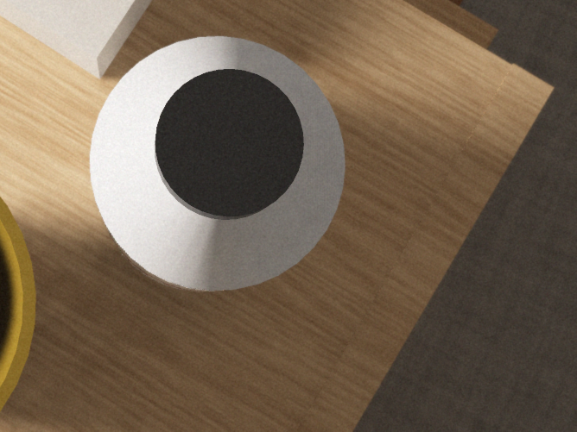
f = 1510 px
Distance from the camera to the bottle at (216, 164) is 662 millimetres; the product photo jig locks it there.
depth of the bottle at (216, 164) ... 662 millimetres
